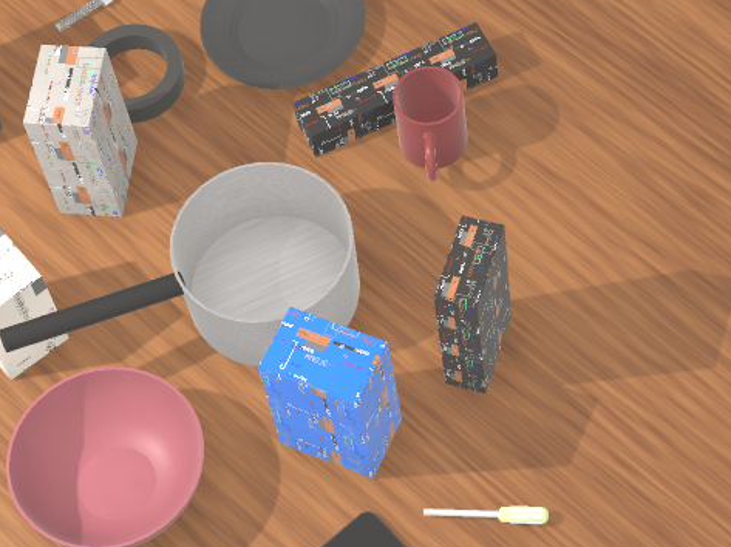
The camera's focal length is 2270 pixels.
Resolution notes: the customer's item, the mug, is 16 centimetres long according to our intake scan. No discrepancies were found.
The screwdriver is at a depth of 278 centimetres.
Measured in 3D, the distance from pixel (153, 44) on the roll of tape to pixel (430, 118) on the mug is 41 centimetres.
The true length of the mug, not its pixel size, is 16 centimetres.
